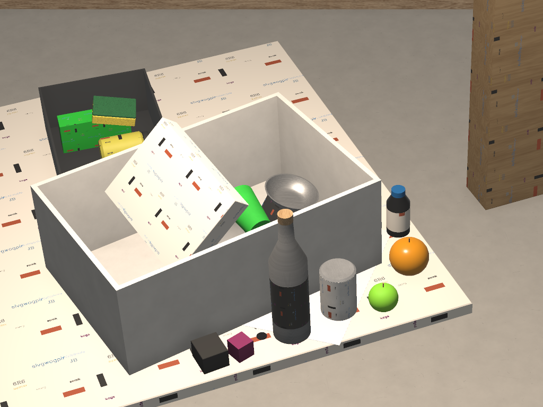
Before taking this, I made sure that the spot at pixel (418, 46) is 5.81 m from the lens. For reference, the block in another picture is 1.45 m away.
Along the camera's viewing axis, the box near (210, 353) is 3.19 m out.
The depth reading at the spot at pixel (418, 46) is 5.81 m.
